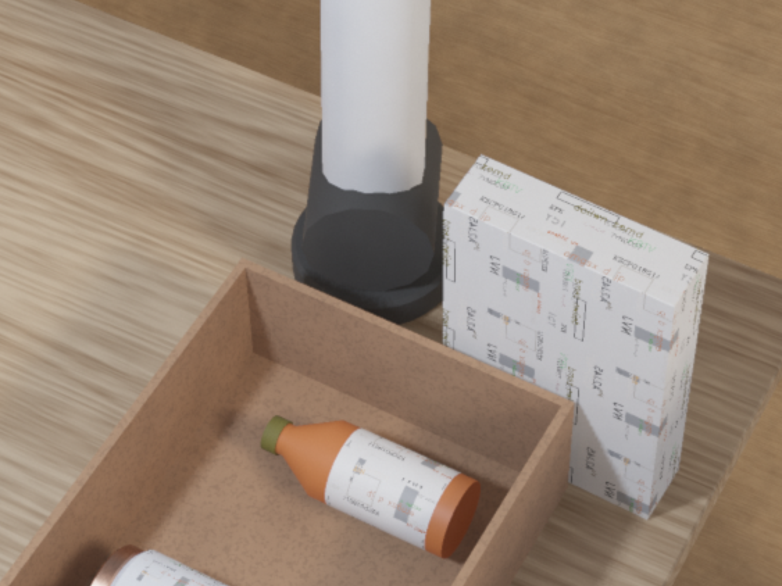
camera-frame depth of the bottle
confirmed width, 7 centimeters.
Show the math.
True size = 7.0 cm (given)
Edges: (350, 514), (384, 439)
Apparent size = √((384 - 350)² + (514 - 439)²) = 82 px
Focal length ≈ 2460 px
Distance from the camera = focal length · true size / apparent size = 2460 · 7.0 / 82 = 210.0 cm
